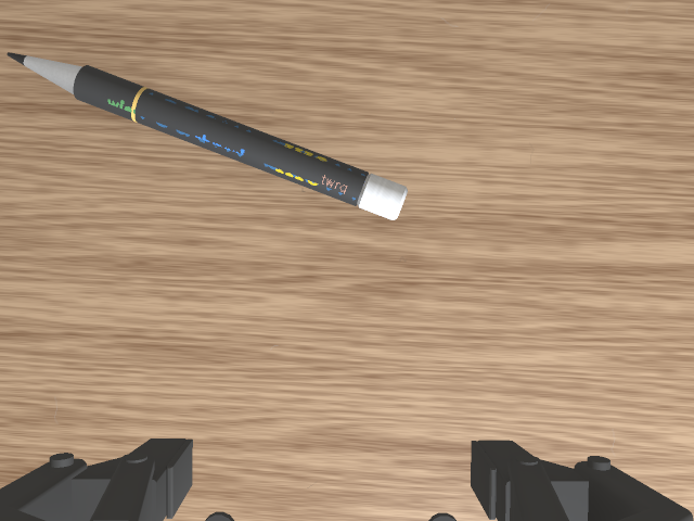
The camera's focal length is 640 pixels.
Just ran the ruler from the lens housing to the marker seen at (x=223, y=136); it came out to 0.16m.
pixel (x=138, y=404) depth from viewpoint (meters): 0.171
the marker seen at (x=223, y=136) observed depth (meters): 0.16
